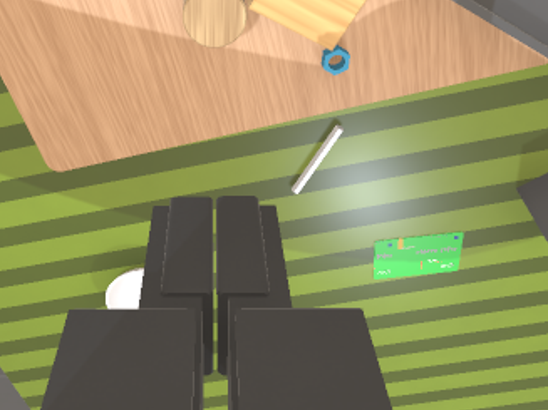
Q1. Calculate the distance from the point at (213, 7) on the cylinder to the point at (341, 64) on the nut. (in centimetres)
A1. 12.5

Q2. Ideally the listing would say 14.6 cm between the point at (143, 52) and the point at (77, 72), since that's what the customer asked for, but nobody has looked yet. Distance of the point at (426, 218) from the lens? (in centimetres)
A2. 54.2

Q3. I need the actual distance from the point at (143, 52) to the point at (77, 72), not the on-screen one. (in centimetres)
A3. 5.6

